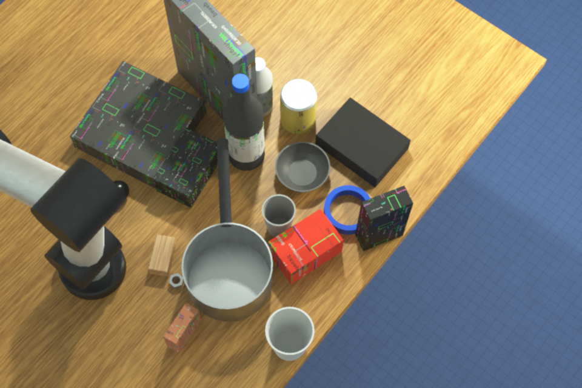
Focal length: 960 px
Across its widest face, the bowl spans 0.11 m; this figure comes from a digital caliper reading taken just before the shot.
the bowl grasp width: 0.11 m
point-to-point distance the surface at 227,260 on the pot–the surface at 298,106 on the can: 0.33 m
